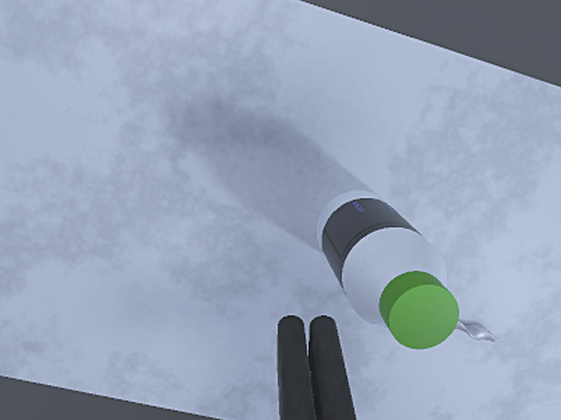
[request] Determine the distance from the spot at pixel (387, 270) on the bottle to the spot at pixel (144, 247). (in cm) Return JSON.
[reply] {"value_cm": 14.5}
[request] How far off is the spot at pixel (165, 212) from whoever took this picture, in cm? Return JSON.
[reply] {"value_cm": 30.5}
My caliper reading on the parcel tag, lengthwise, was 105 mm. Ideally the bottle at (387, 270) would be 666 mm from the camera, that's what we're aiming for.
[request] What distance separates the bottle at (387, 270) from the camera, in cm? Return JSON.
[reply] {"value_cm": 24}
